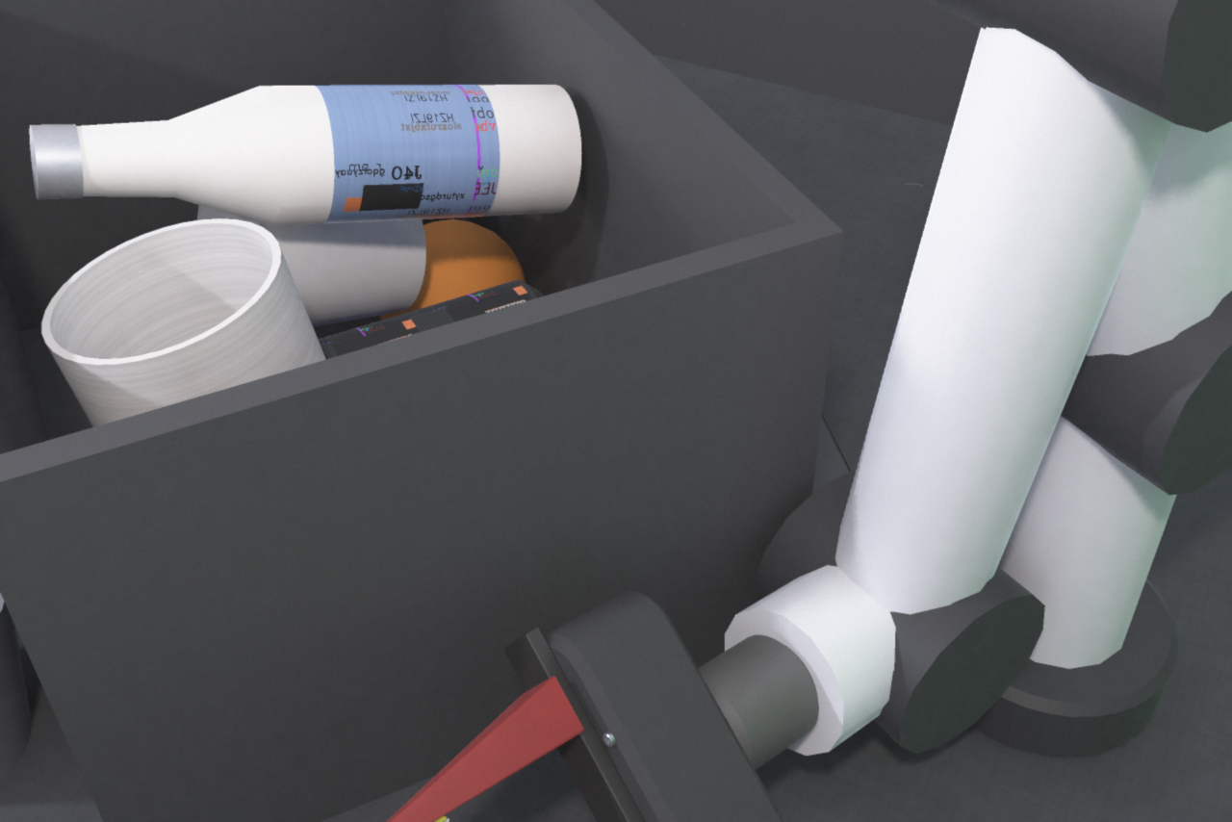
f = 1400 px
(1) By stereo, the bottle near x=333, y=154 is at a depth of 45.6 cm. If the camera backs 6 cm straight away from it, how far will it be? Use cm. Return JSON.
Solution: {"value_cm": 51.6}
